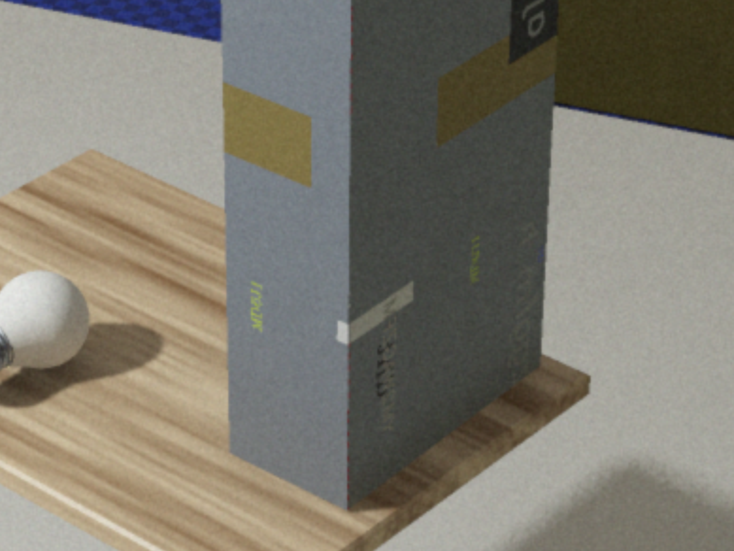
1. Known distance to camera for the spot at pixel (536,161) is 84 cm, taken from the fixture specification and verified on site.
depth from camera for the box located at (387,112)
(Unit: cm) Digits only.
76.7
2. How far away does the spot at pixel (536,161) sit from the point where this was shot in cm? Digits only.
84
